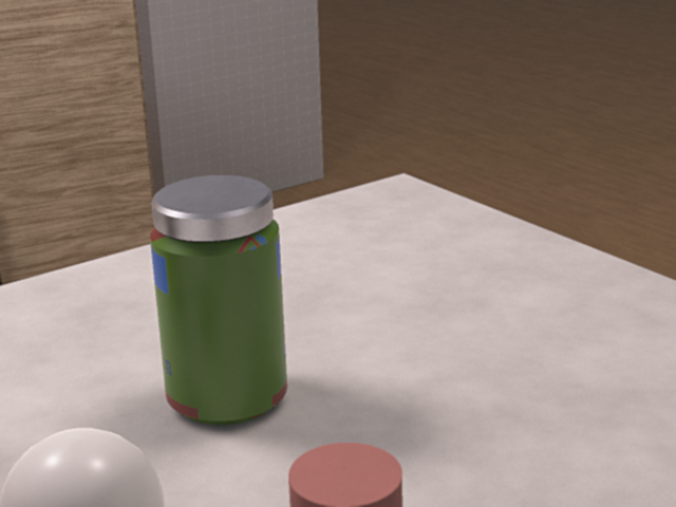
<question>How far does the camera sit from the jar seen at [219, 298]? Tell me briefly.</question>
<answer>Maybe 570 millimetres.</answer>
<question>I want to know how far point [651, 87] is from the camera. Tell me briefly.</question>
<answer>I'd estimate 3813 millimetres.</answer>
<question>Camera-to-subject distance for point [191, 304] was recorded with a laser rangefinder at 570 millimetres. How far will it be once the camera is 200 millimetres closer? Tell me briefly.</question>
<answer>That comes to 370 millimetres.</answer>
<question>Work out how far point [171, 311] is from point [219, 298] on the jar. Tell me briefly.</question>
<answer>It comes to 28 millimetres.</answer>
